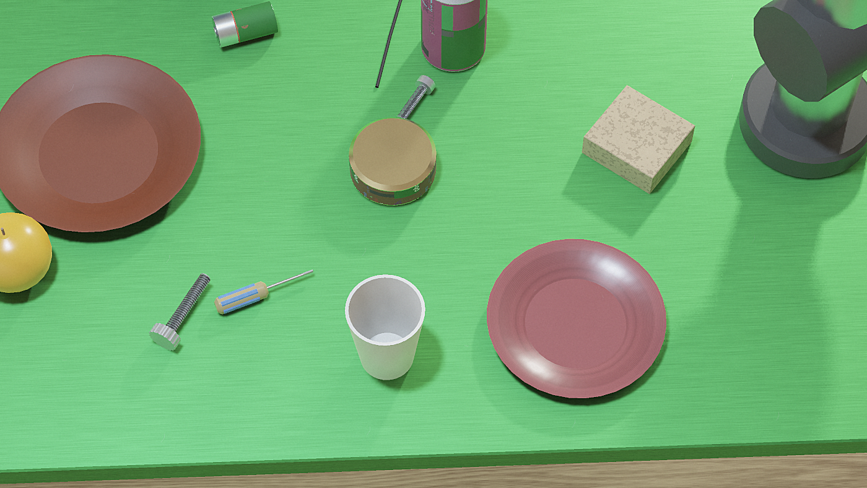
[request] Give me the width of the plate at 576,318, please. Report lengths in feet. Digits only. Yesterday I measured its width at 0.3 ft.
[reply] 0.3
